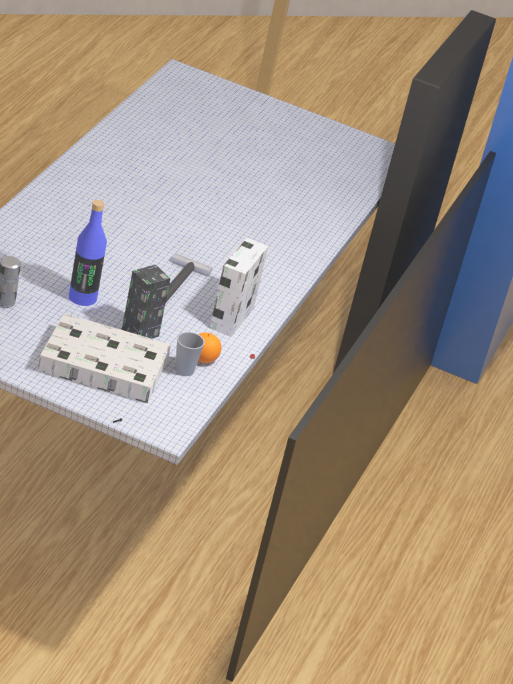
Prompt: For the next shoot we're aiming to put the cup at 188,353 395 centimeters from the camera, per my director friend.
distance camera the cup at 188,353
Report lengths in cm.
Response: approximately 468 centimeters

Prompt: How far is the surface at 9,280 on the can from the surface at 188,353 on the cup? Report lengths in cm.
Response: approximately 51 centimeters

